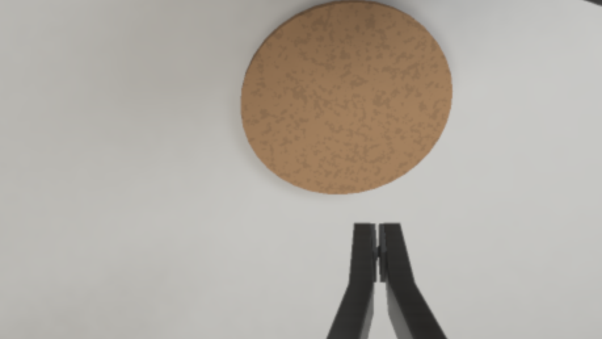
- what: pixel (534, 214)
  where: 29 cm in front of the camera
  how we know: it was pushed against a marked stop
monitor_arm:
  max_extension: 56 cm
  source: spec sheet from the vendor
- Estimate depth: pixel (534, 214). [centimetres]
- 29 cm
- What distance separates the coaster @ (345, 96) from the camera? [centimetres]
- ~23.7 cm
